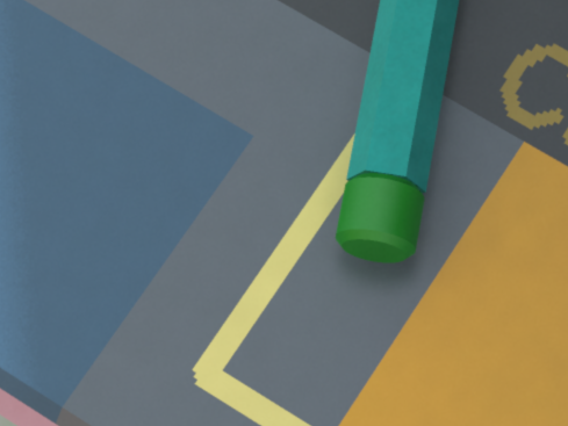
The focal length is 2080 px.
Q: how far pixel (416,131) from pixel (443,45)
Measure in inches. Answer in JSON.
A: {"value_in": 0.5}
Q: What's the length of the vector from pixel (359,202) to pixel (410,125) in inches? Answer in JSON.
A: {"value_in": 0.5}
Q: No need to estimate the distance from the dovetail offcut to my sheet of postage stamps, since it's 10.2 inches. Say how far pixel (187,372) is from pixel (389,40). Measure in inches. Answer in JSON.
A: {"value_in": 2}
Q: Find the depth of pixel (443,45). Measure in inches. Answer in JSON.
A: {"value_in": 10.8}
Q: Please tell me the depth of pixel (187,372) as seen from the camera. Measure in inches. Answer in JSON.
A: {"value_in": 10.6}
